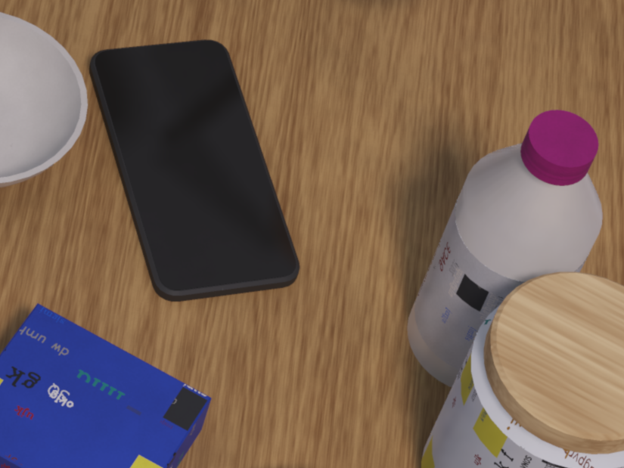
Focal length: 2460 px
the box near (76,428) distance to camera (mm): 1043
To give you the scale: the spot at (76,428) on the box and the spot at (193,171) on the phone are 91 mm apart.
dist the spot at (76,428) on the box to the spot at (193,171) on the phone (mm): 91
